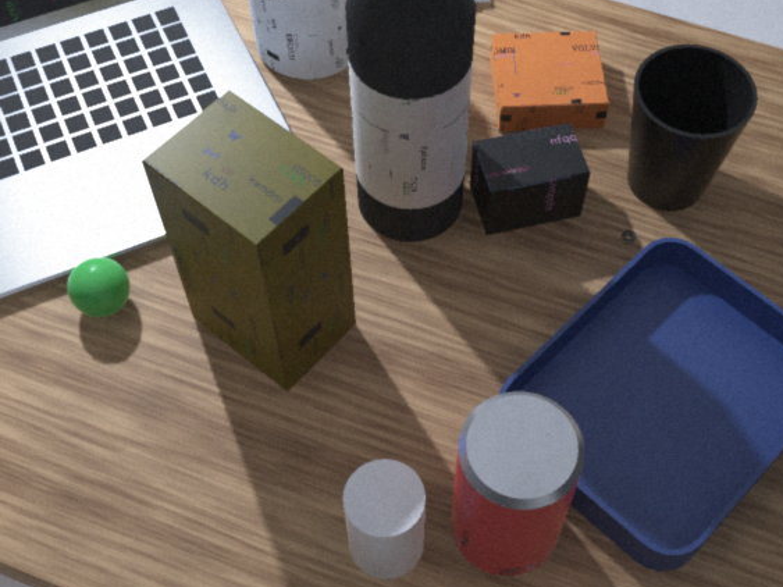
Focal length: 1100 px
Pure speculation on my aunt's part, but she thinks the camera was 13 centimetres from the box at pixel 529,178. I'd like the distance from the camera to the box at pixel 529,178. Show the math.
Physical size ≈ 8.4 cm
Edges: (471, 190), (587, 166)
Apparent size = sqrt((587 - 471)^2 + (190 - 166)^2) = 118 px
Depth = focal length * physical size / apparent size = 1100 * 8.4 / 118 = 78.3 cm
